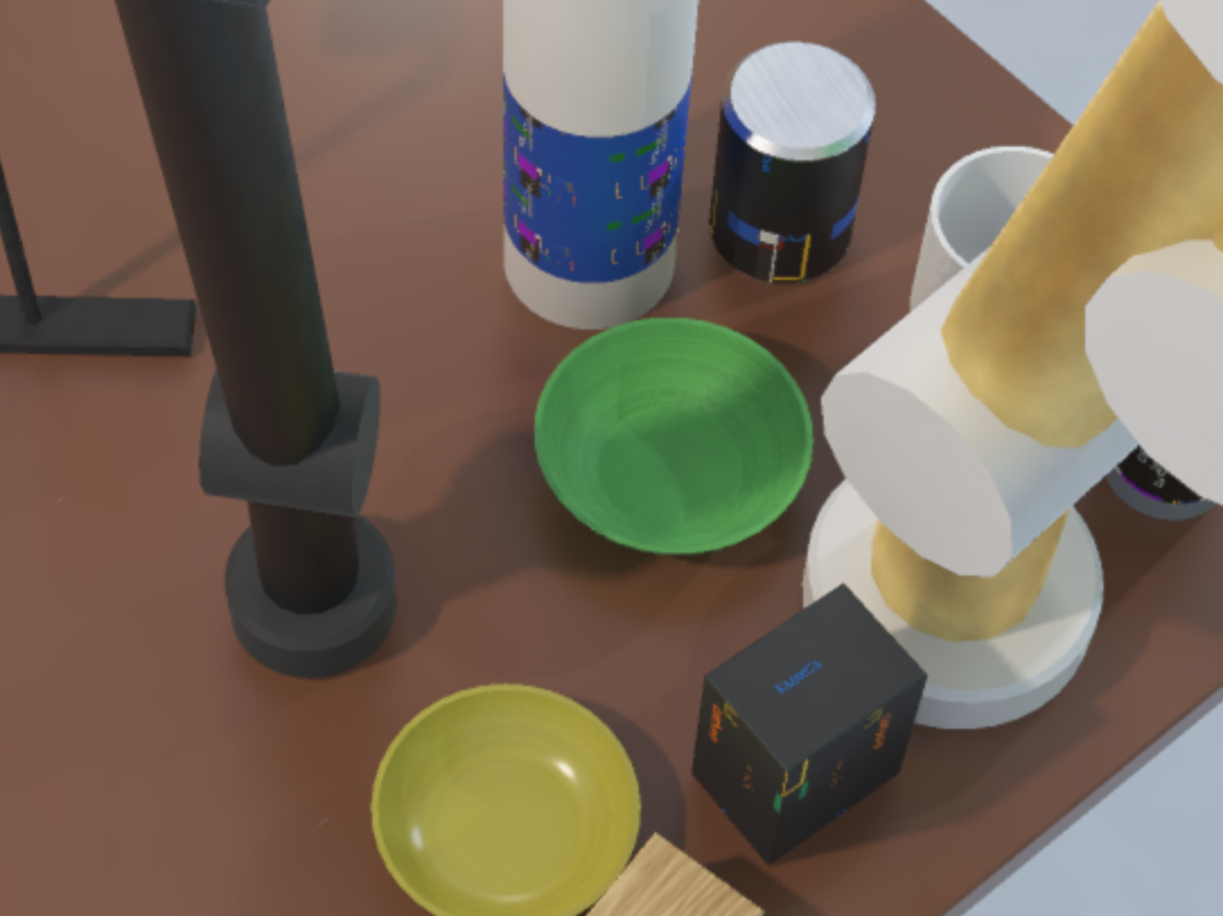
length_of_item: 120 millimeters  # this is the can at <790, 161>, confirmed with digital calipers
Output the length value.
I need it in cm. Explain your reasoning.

Actual span ≈ 12.0 cm (your figure)
There's nothing to calculate: the length is 12.0 cm.
